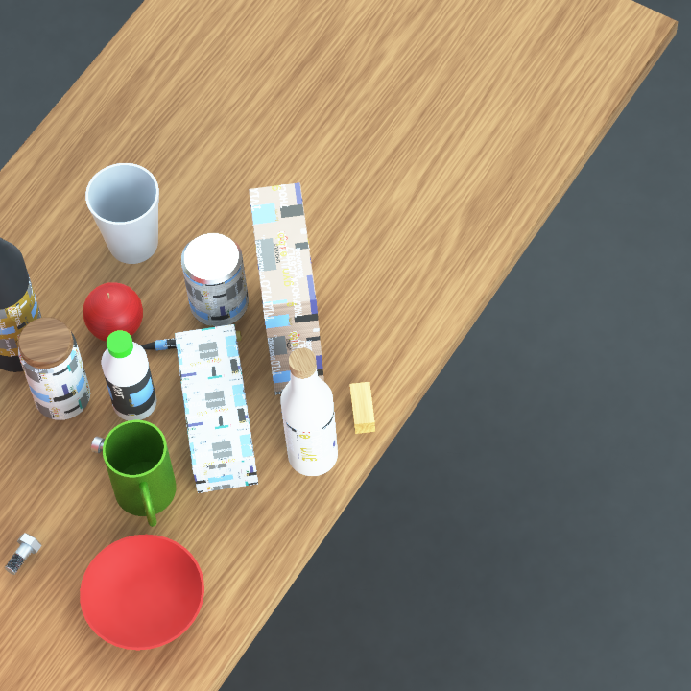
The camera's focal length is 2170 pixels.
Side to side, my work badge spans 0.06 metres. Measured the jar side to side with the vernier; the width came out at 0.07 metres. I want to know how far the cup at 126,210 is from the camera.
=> 2.86 metres.
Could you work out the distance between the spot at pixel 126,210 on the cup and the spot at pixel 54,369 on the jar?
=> Straight line: 0.32 metres.
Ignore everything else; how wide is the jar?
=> Based on your figure, 0.07 metres.
